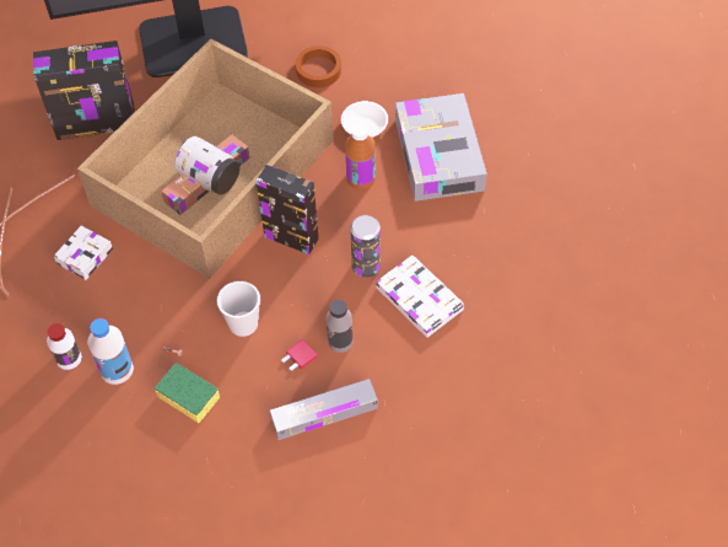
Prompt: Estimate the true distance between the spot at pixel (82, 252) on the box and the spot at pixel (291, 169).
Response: 0.43 metres

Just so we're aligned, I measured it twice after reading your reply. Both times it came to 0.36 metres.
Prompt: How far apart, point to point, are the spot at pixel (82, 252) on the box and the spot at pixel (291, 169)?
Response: 0.36 metres

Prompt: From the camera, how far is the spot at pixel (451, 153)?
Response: 1.93 metres

